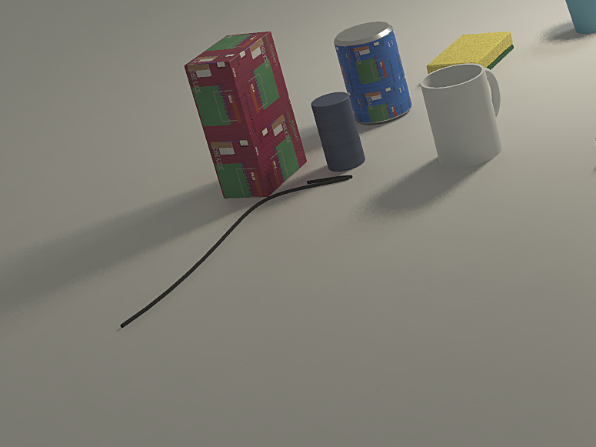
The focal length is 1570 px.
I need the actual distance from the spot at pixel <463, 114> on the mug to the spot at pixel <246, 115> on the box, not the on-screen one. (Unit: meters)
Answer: 0.24
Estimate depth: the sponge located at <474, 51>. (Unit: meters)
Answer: 2.01
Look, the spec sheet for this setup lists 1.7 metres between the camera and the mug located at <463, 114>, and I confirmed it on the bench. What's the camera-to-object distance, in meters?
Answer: 1.7
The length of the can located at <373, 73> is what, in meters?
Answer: 0.12
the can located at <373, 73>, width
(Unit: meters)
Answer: 0.07
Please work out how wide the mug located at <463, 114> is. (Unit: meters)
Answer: 0.08
